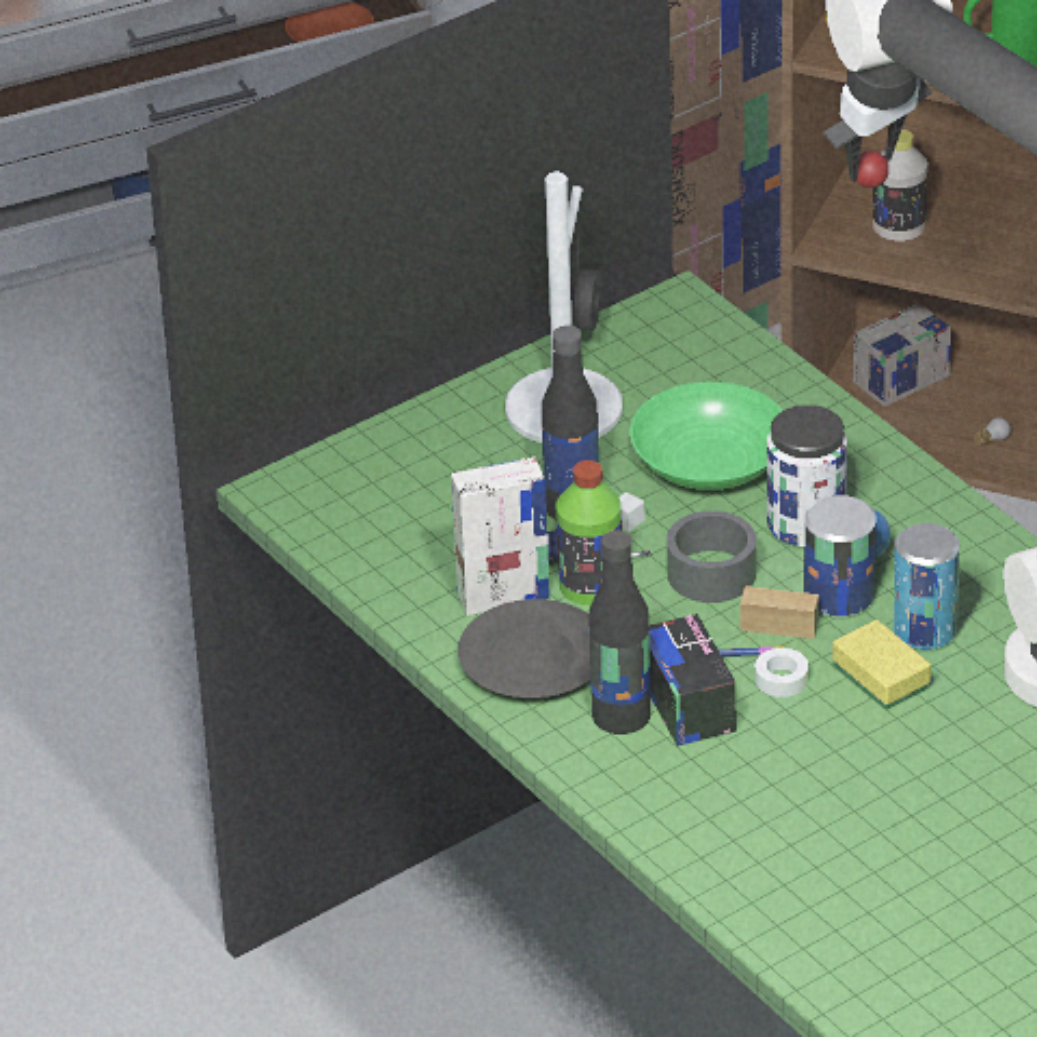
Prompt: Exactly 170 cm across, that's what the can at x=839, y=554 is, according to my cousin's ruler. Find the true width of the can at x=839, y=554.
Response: About 7 cm, going by the photo. Is 170 cm a typo?

